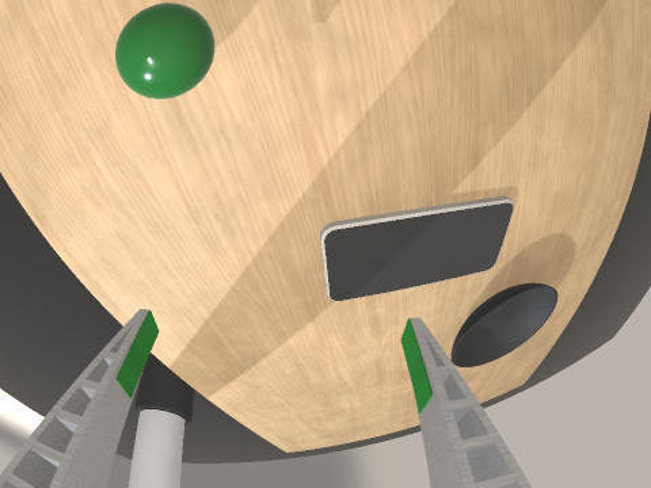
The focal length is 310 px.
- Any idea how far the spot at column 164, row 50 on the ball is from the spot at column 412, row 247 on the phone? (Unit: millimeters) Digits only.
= 200
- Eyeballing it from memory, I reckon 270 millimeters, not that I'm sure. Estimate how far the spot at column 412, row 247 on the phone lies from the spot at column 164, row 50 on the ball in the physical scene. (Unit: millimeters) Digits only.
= 200
